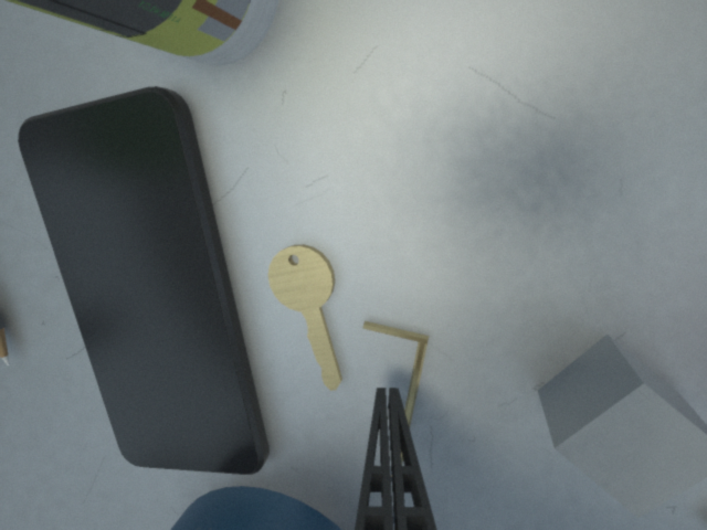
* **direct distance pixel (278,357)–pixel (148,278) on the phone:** 0.06 metres.
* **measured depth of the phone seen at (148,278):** 0.16 metres.
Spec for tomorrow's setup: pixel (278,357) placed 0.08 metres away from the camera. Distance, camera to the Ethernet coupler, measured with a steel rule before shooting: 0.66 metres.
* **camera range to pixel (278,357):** 0.16 metres.
